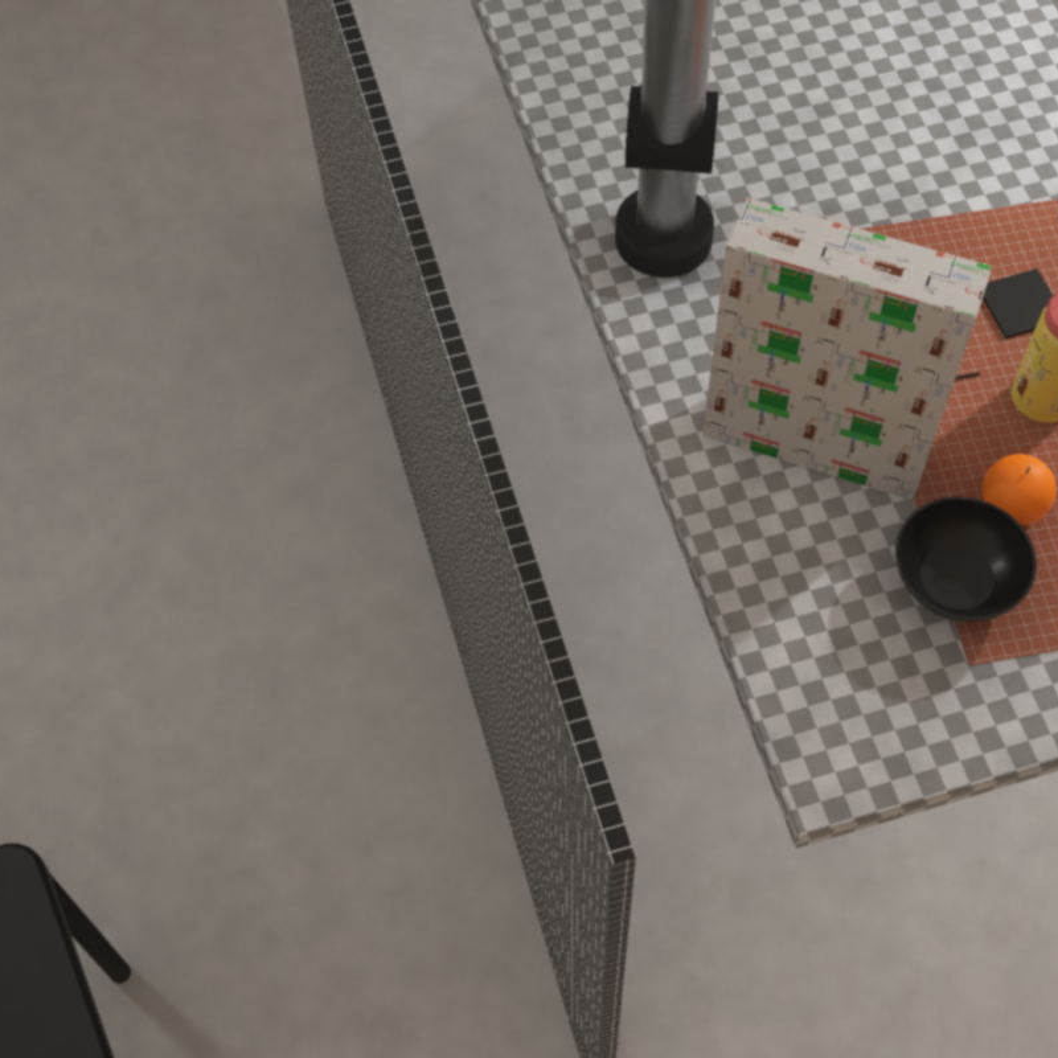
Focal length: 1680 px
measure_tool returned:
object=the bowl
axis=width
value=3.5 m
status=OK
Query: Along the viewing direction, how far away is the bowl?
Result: 1.52 m
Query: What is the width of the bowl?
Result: 3.5 m can't be right. It looks like about 0.12 m.
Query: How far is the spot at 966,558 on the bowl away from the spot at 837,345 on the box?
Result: 0.25 m
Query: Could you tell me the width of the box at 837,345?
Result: 0.2 m
